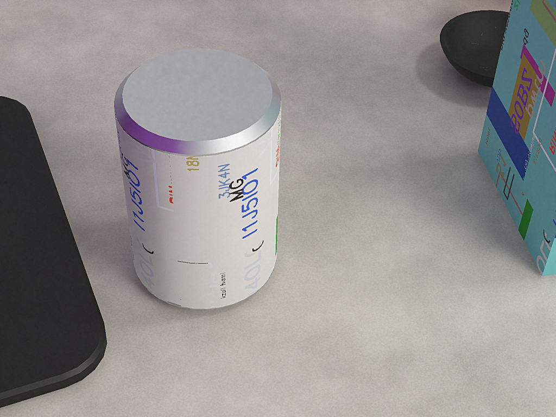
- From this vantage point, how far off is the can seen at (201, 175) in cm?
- Close to 40.4 cm.
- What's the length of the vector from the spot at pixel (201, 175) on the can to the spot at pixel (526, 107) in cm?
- About 18.4 cm apart.
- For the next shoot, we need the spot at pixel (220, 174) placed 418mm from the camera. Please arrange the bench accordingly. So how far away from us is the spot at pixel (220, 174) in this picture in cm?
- Roughly 40.6 cm from the viewpoint.
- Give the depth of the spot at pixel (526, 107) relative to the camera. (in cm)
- That's 48.7 cm.
